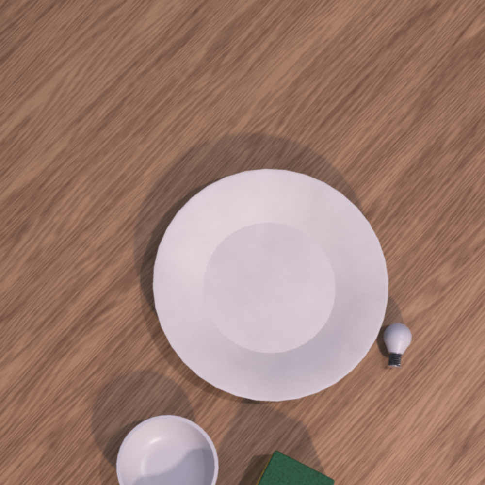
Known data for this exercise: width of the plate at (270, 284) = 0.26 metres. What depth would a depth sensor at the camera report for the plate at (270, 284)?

1.73 metres

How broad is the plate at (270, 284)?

0.26 metres

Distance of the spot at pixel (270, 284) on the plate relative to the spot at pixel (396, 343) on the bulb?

0.15 metres

